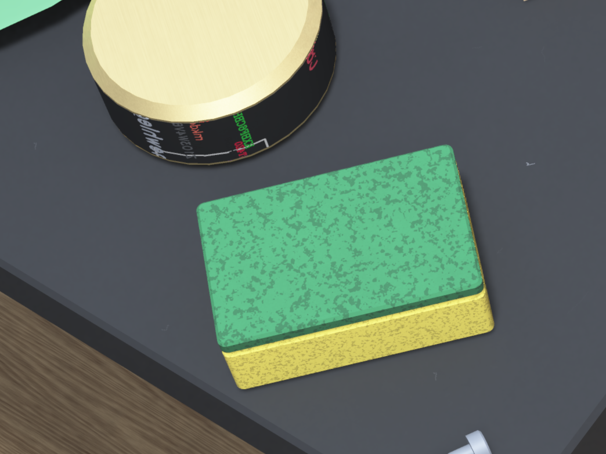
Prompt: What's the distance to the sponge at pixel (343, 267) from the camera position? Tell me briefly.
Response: Roughly 88.9 cm from the viewpoint.

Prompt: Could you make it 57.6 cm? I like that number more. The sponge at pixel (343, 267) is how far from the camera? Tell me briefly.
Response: That's 88.9 cm.

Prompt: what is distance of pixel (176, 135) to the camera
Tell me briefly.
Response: 94.2 cm.

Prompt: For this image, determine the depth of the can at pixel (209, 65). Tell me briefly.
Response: I'd estimate 93.9 cm.

